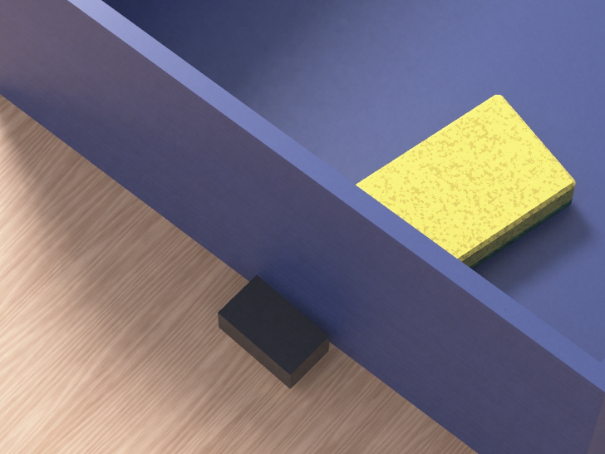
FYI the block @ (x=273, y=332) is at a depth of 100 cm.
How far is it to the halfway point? 50 cm.
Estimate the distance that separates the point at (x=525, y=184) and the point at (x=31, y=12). About 21.9 cm.
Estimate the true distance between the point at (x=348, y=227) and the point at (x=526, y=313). About 7.8 cm.
